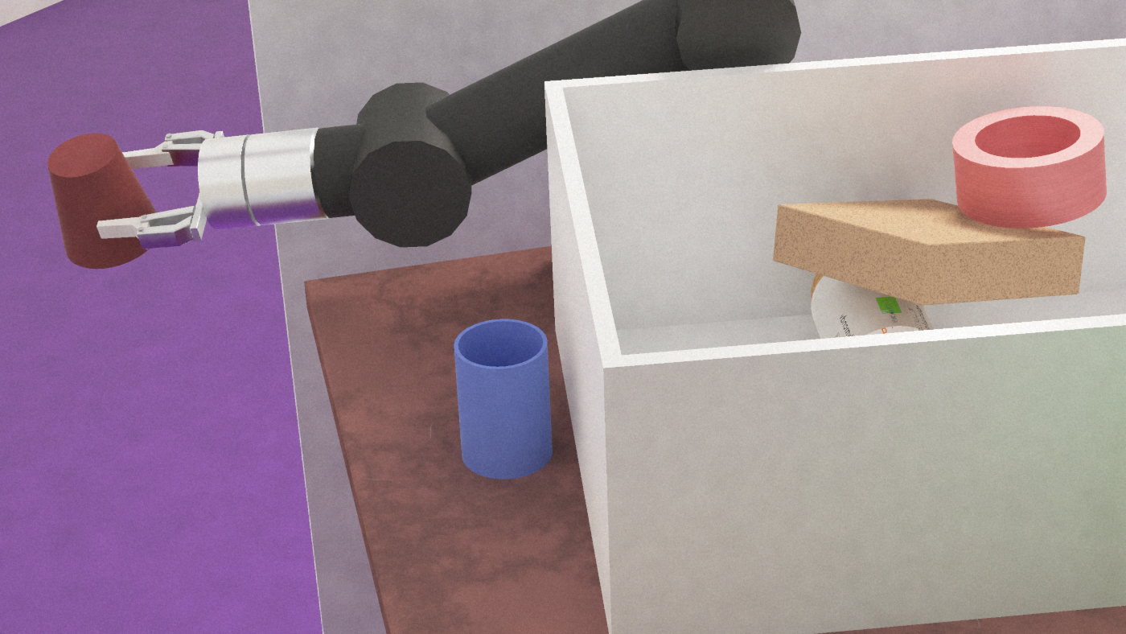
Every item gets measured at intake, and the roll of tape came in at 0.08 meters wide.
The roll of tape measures 0.08 meters across.
